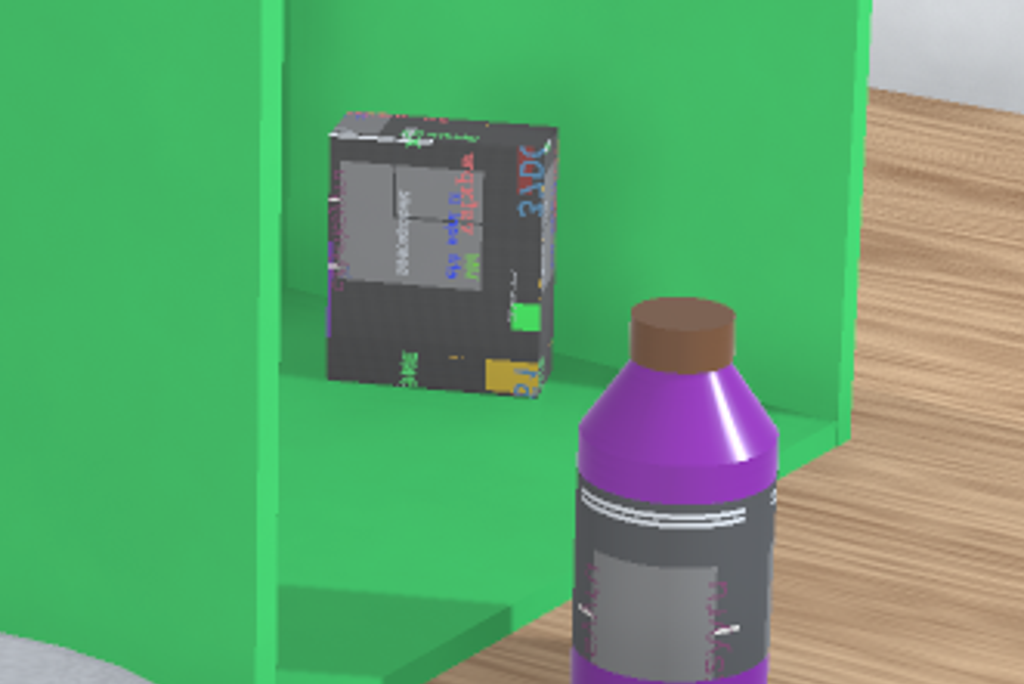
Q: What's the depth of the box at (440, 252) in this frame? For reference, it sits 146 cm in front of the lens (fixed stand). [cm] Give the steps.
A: Depth: about 146.0 cm (given)
Answer: 146.0 cm
